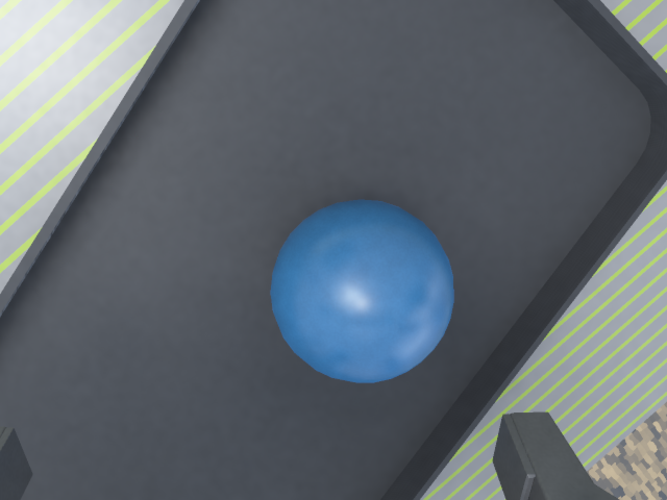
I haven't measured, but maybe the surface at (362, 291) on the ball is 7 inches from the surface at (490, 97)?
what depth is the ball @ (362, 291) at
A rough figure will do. 7 inches from the camera.
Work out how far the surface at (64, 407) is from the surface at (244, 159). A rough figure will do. The distance is about 5 inches.
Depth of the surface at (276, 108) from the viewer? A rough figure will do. Roughly 8 inches.
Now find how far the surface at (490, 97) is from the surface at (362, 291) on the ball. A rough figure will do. The distance is about 4 inches.
